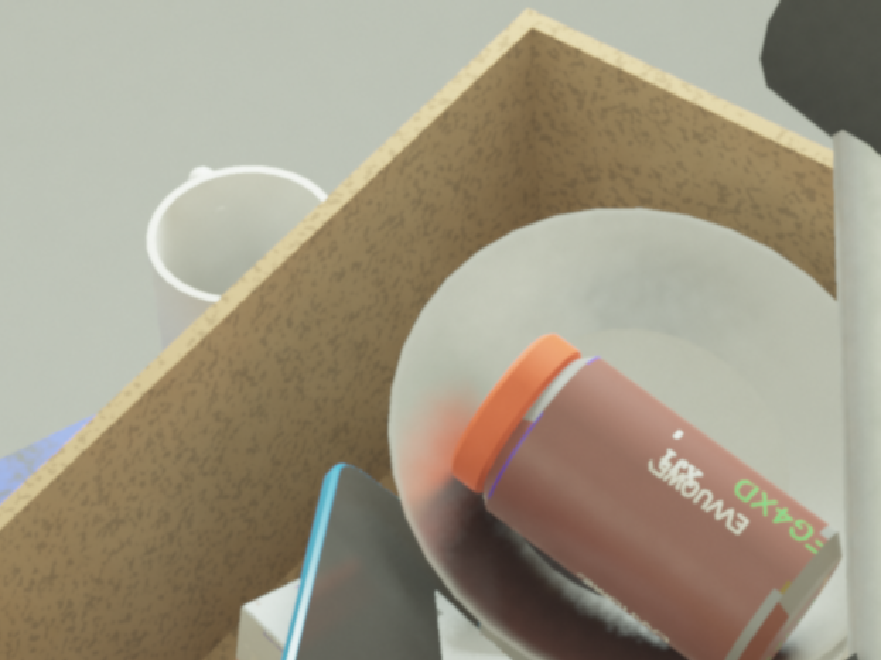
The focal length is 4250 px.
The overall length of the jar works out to 0.14 m.
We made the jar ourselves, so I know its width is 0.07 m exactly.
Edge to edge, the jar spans 0.07 m.
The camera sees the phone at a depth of 1.55 m.
